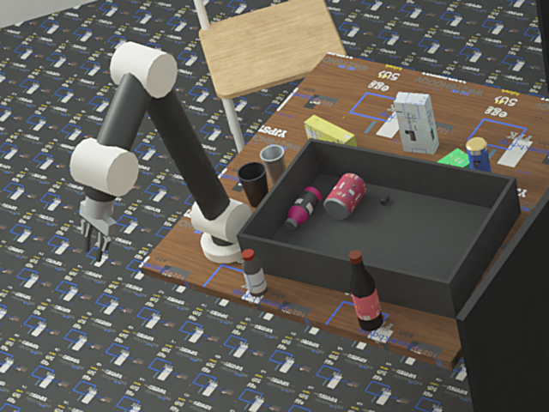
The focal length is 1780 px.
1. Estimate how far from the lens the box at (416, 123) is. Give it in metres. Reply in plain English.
The depth is 4.75 m.
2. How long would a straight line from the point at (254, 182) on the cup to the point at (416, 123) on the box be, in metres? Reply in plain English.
I'd say 0.46 m.
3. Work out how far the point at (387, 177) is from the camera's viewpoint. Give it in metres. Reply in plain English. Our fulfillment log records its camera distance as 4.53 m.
The answer is 4.53 m.
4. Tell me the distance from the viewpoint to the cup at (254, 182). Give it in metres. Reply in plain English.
The camera is 4.54 m from the cup at (254, 182).
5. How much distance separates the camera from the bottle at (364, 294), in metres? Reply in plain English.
That's 4.11 m.
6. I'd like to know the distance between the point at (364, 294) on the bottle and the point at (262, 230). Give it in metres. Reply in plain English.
It comes to 0.44 m.
